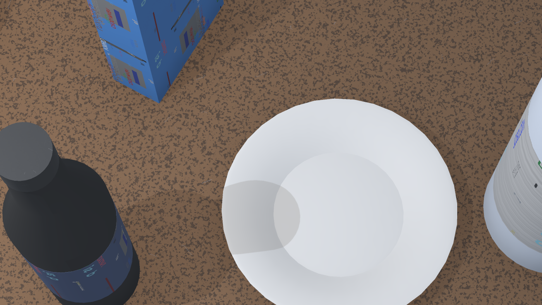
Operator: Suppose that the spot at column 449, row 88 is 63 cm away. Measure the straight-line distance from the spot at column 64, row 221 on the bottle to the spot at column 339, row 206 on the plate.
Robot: It comes to 17.7 cm.
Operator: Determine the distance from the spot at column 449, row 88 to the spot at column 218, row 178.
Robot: 13.2 cm
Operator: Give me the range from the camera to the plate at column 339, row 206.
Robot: 60.5 cm from the camera.
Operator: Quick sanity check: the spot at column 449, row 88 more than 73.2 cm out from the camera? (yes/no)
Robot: No
